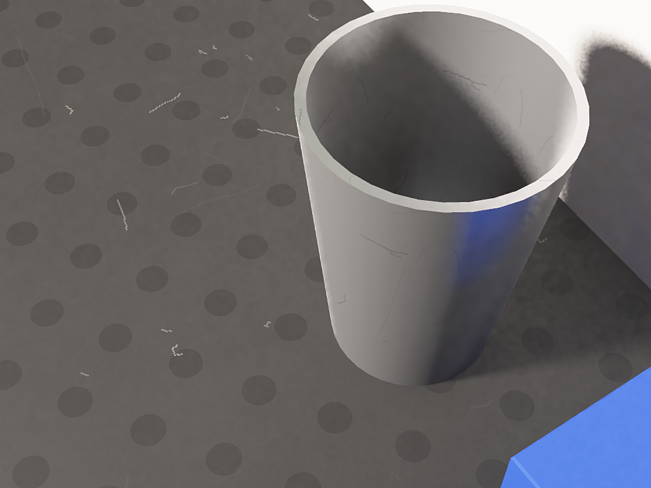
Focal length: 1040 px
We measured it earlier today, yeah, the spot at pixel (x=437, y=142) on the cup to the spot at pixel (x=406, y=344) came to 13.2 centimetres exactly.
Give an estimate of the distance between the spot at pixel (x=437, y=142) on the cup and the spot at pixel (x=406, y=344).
13.2 centimetres

